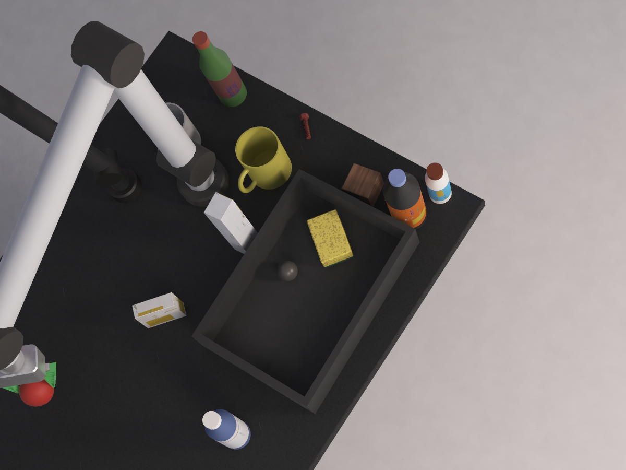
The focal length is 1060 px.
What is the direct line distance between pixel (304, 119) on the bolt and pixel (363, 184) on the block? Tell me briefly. Approximately 0.22 m.
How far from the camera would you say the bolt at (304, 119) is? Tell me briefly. Looks like 2.14 m.
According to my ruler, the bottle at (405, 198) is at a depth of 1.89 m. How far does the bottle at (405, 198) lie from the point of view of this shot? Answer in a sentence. It's 1.89 m, as stated.
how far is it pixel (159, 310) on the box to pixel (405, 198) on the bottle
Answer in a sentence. I get 0.51 m.
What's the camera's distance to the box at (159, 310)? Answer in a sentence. The camera is 2 m from the box at (159, 310).
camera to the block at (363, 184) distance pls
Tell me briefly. 2.01 m.
